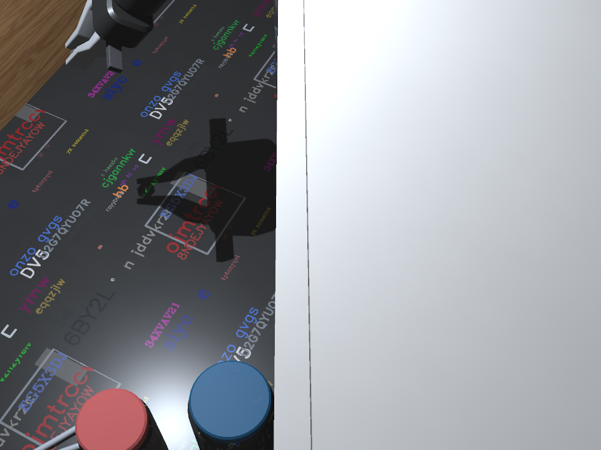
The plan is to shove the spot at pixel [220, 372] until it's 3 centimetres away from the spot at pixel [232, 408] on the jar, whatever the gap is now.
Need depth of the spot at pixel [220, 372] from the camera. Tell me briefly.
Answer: 72.4 centimetres or so.
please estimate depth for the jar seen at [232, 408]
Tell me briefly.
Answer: 70.4 centimetres.
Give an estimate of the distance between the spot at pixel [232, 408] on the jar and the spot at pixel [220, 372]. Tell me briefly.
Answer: Straight line: 3.8 centimetres.
